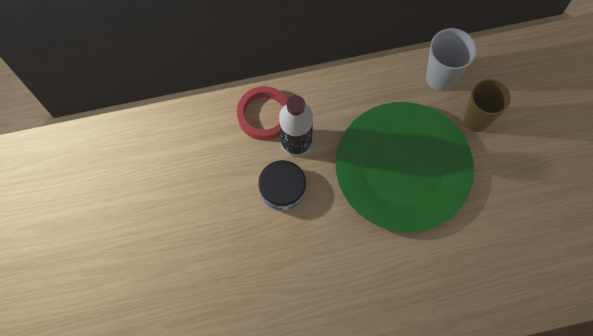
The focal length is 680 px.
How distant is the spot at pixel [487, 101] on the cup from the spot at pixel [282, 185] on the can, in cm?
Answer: 40.5 centimeters.
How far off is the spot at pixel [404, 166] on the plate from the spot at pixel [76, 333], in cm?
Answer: 63.9 centimeters.
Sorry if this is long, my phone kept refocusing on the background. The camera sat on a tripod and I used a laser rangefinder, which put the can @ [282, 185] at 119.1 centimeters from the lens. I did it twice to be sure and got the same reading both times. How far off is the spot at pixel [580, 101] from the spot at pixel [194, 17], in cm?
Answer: 92.1 centimeters.
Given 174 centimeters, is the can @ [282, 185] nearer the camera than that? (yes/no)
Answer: Yes.
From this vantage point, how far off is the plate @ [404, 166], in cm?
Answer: 123.3 centimeters.
